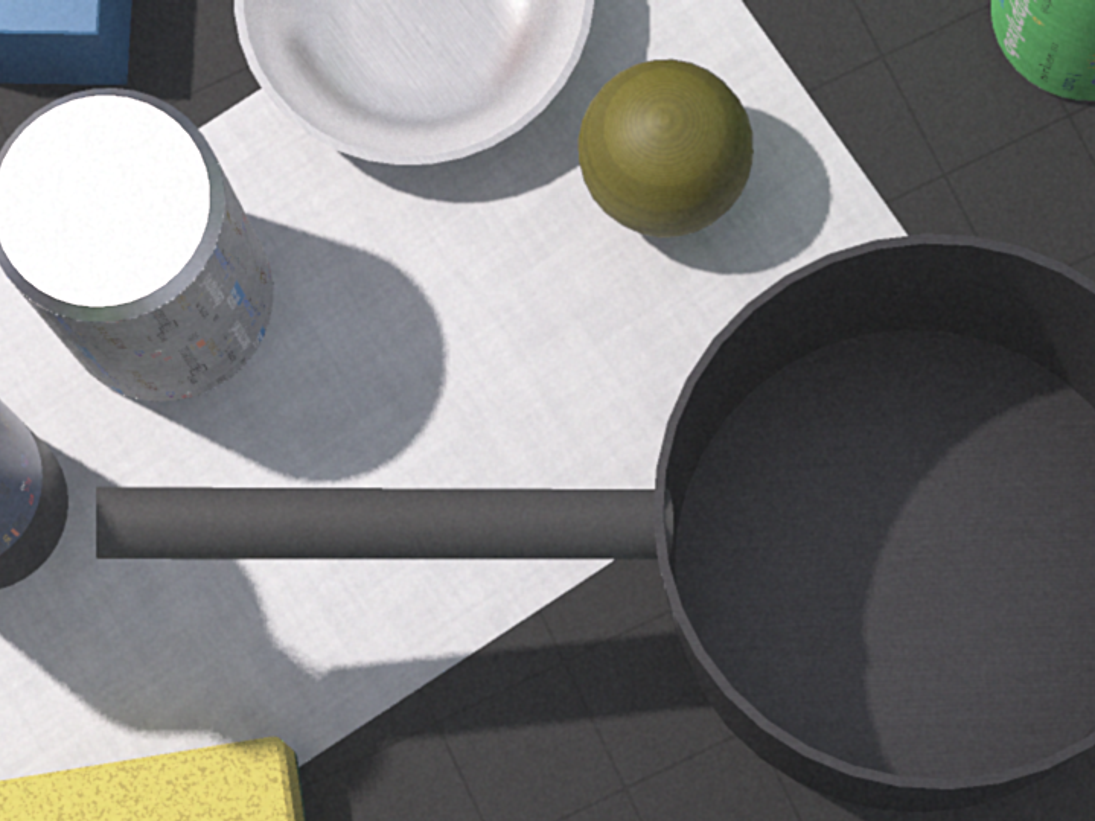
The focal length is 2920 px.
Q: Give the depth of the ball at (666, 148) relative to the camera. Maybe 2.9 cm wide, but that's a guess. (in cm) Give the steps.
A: Real size ≈ 5.6 cm
Edge pixels: (579, 148), (753, 148)
Size in the image = 753 - 579 = 174 px
Distance from the camera = focal length * real size / size in the image = 2920 * 5.6 / 174 = 94.0 cm
